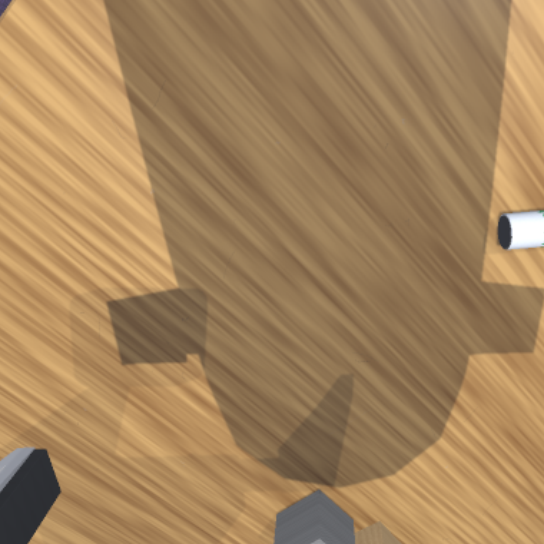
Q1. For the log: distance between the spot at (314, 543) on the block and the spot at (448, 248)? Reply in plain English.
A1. I get 6.1 inches.

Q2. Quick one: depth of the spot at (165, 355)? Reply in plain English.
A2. It's 8.2 inches away.

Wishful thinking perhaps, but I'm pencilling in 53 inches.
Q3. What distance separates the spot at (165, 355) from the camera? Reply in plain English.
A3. Estimated at 8.2 inches.

